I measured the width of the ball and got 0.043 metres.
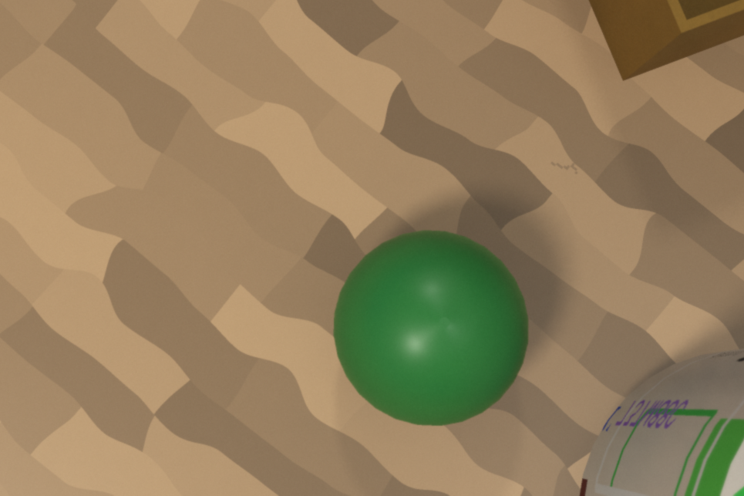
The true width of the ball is 0.043 metres.
